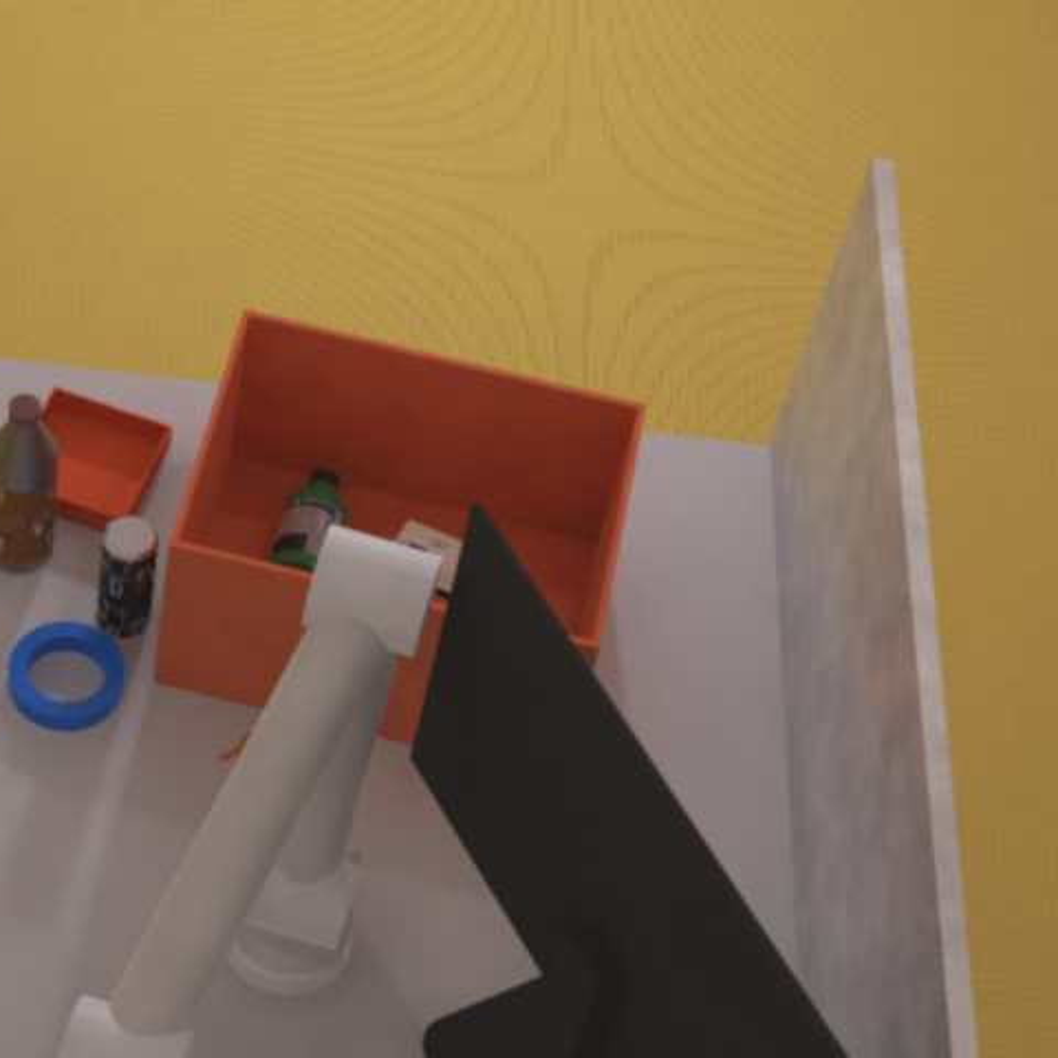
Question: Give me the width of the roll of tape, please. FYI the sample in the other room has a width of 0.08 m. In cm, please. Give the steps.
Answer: Distance ≈ 274.9 cm
Edge pixels: (7, 676), (124, 676)
Span in pixels = 124 − 7 = 117 px
Focal length ≈ 2890 px
Physical span = distance × span in pixels / focal length = 274.9 × 117 / 2890 = 11.1 cm
